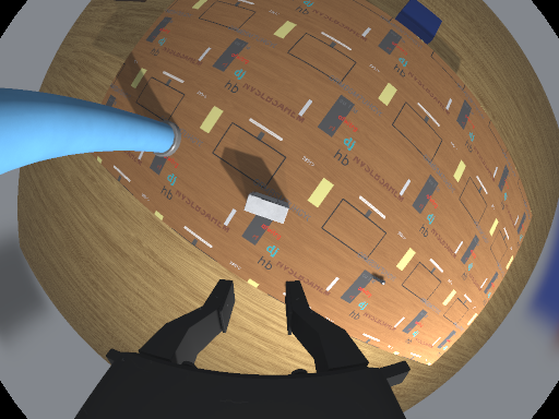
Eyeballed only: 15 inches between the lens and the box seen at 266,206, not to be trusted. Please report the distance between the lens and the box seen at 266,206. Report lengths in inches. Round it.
16 inches.
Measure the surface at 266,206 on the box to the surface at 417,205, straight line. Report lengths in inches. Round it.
15 inches.
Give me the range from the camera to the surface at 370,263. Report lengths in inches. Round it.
18 inches.
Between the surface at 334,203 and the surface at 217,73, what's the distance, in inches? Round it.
16 inches.
